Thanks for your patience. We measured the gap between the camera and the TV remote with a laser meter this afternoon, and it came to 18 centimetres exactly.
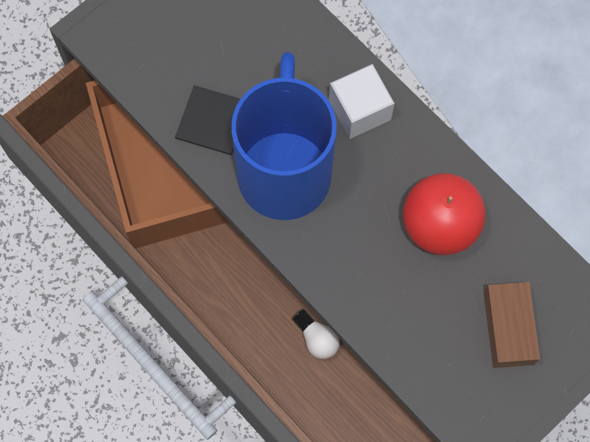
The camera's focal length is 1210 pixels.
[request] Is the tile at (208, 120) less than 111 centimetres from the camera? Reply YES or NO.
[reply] YES
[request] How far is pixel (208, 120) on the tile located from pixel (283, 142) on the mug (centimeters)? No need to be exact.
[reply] 6 centimetres
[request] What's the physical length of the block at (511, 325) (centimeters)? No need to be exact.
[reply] 6 centimetres
